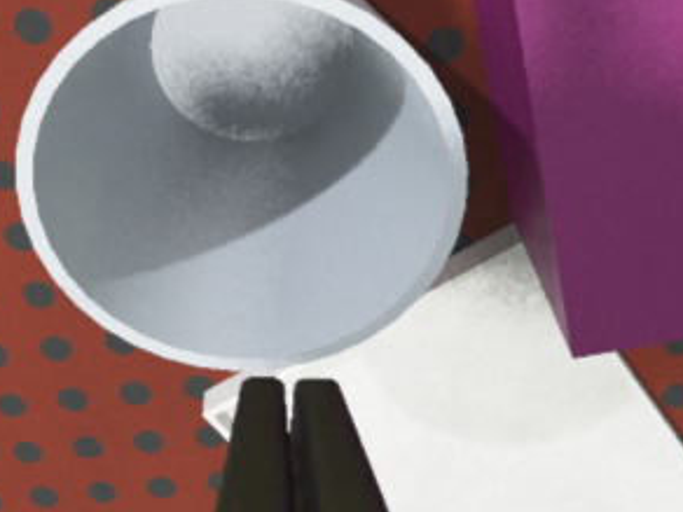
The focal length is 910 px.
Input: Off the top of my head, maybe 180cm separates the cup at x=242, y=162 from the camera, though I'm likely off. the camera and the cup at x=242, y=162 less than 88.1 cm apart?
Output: Yes.
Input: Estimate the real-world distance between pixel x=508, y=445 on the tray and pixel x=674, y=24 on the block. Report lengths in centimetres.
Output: Approx. 17.2 cm.
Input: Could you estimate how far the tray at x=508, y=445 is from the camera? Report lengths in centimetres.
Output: Approx. 31 cm.
